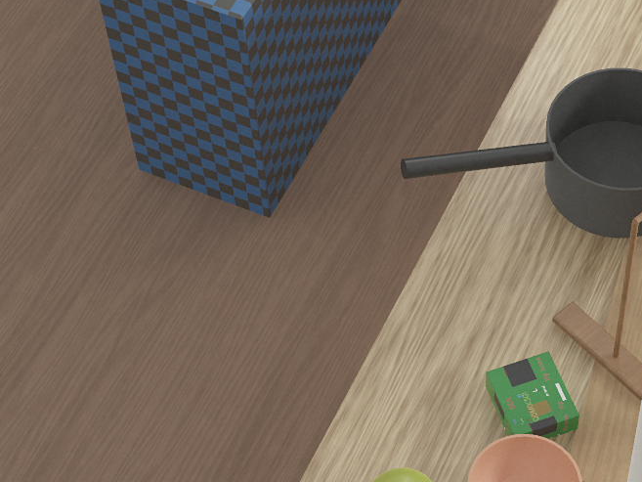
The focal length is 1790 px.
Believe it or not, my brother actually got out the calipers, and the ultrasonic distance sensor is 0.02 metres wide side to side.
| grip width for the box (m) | 0.08 |
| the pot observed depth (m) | 2.07 |
